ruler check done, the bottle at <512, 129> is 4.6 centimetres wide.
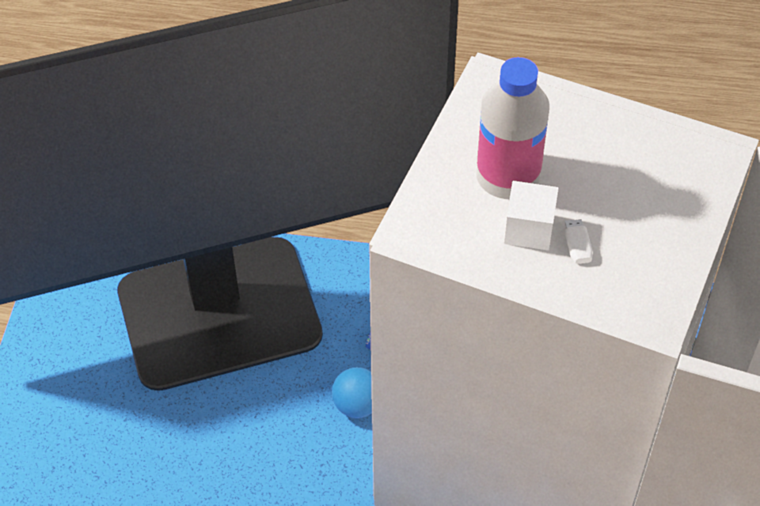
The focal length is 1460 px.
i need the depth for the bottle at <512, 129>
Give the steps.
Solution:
True size ≈ 4.6 cm (as stated)
Edges: (480, 125), (546, 131)
Apparent size = √((546 − 480)² + (131 − 125)²) = 66 px
Depth = focal length × true size / apparent size = 1460 × 4.6 / 66 = 101.8 cm
